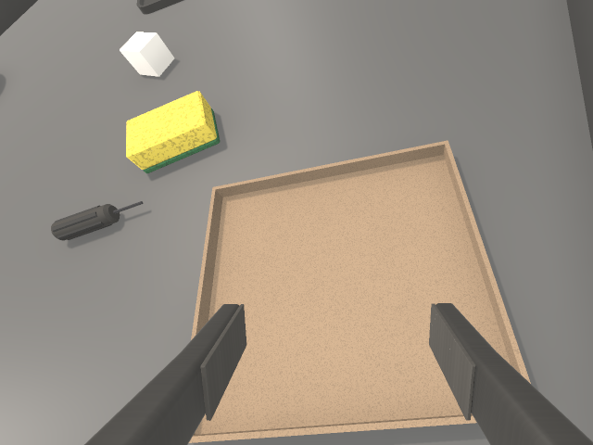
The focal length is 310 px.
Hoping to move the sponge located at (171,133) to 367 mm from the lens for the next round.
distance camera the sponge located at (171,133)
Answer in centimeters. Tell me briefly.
The depth is 33.9 centimetres.
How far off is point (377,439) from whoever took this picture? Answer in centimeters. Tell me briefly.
Looks like 18.5 centimetres.
